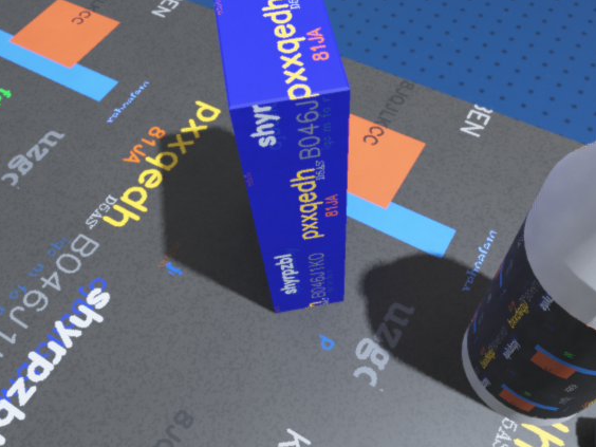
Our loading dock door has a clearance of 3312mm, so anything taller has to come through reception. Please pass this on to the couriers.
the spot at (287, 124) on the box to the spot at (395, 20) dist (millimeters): 1378
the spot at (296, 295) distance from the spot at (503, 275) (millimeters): 118
